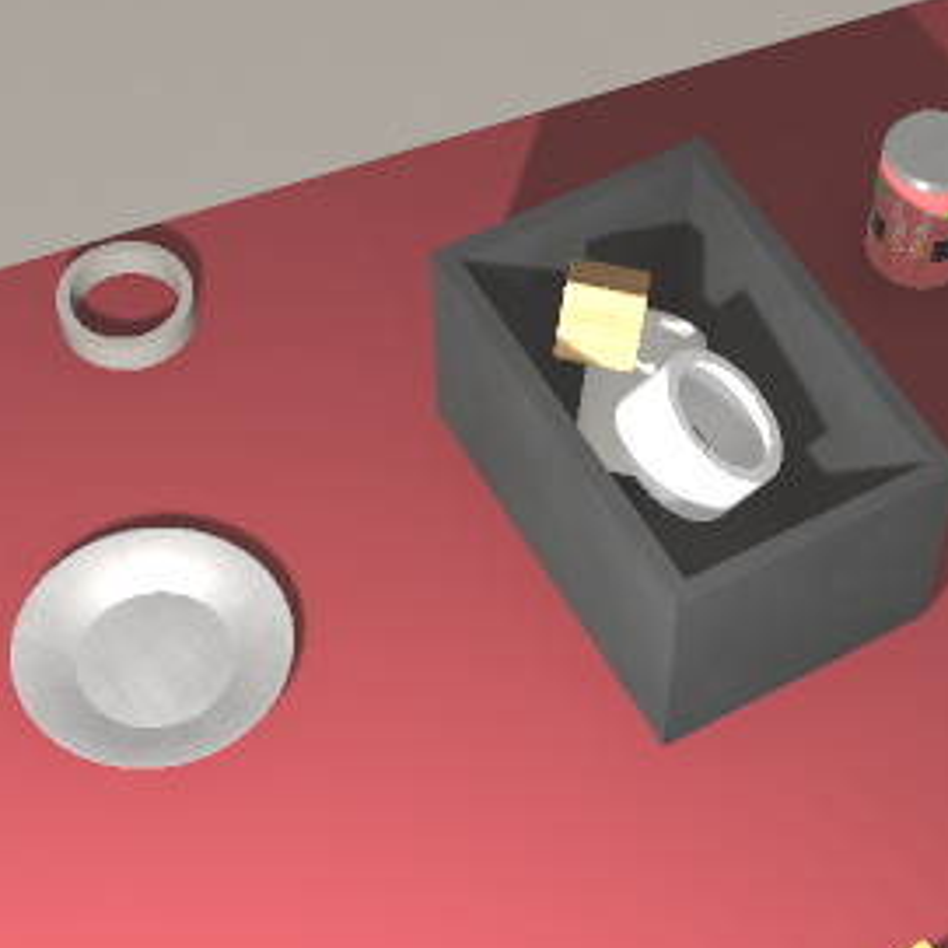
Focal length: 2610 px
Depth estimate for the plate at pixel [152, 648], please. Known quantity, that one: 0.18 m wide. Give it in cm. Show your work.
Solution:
Real size ≈ 18.0 cm (your figure)
Opposite edges: (12, 648), (292, 648)
Size in pixels = 292 − 12 = 280 px
Distance from the camera = focal length × real size ÷ size in pixels = 2610 × 18.0 ÷ 280 = 167.8 cm
